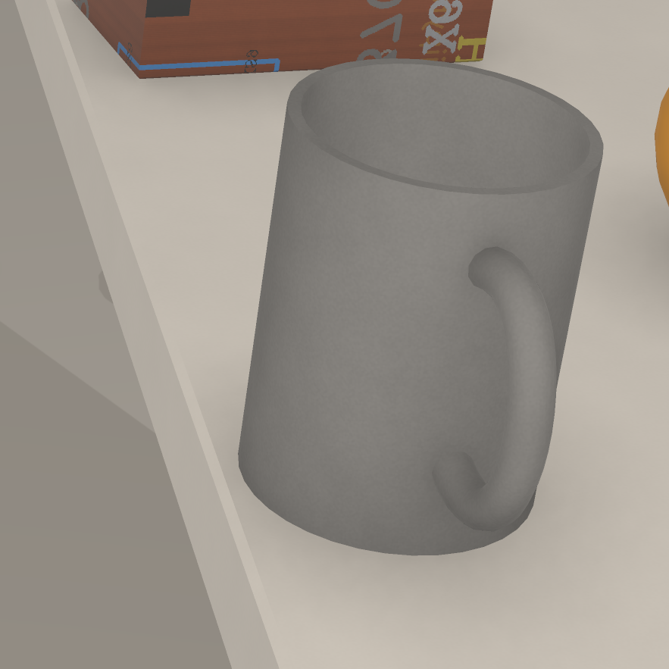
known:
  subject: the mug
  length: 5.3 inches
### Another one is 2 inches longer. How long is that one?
7.3 inches

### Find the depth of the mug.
28.4 inches

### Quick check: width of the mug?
3.2 inches

